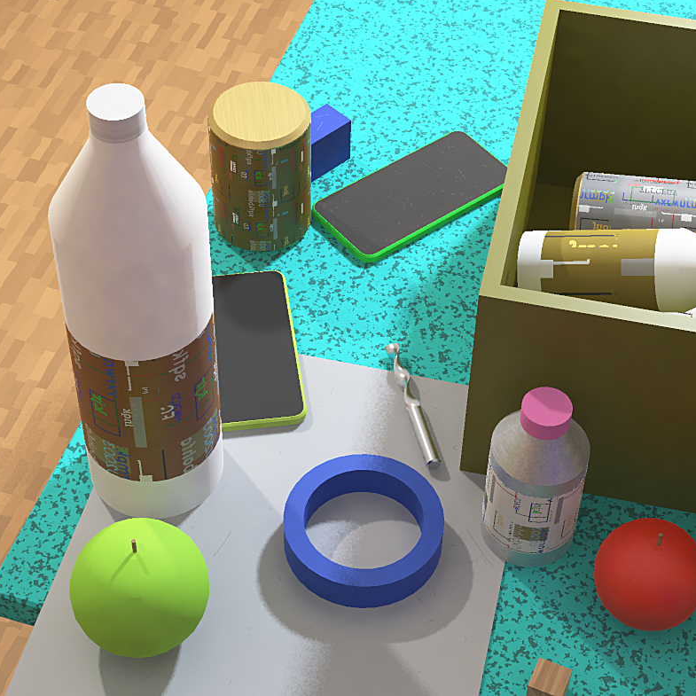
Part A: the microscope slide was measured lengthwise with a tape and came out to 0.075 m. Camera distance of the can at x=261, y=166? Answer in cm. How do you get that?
Actual size: about 12.6 cm
Edges: (259, 82), (259, 251)
Apparent size = 251 - 82 = 169 px
Focal length: about 1610 px
Depth = focal length * actual size / apparent size = 1610 * 12.6 / 169 = 120.0 cm
